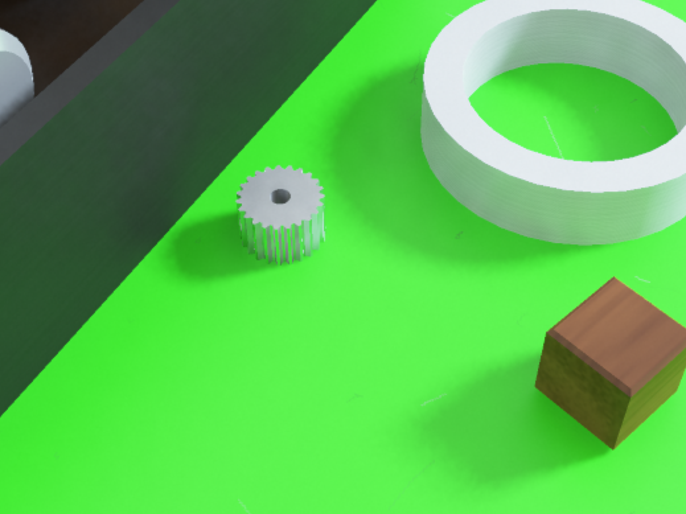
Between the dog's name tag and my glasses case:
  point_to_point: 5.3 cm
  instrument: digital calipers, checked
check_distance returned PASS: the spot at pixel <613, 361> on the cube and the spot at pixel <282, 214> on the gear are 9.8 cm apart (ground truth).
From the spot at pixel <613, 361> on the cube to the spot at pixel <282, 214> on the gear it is 9.8 cm.
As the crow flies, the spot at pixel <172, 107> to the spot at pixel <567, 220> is 11.1 cm.
